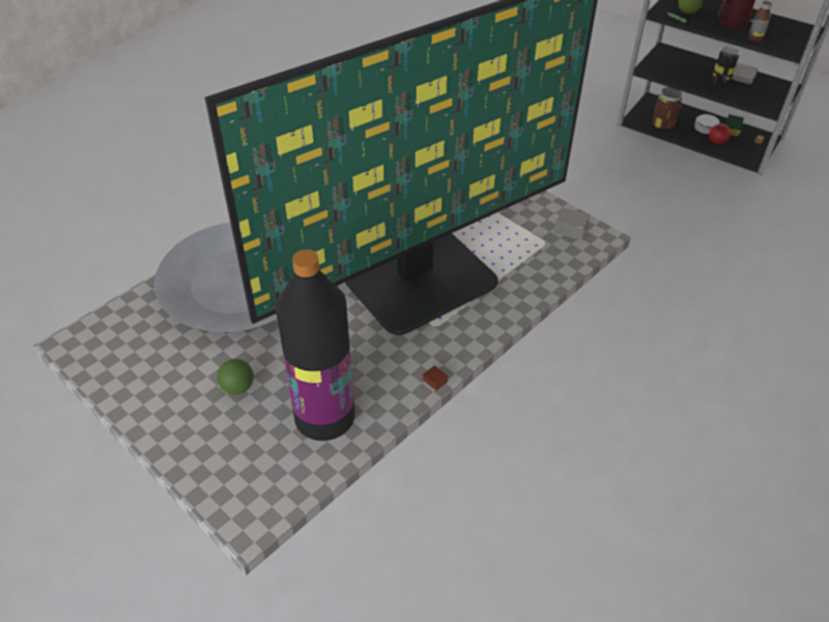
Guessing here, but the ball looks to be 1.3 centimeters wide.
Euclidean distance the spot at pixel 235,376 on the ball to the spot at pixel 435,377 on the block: 29.1 centimeters
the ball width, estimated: 5.1 centimeters
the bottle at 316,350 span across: 8.5 centimeters
